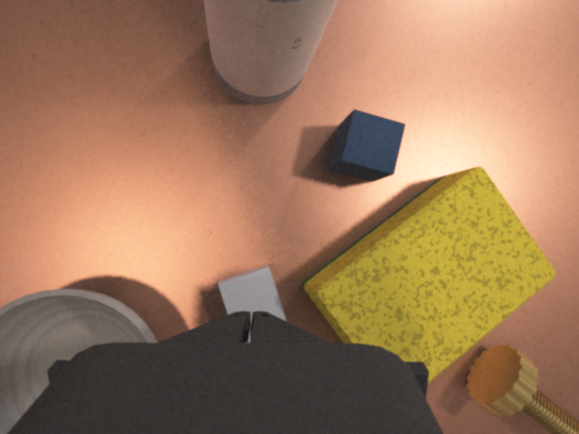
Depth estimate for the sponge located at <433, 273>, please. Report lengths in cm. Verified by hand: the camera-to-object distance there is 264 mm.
26.4
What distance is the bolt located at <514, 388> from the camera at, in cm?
27.1
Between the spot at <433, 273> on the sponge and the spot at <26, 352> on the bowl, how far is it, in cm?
27
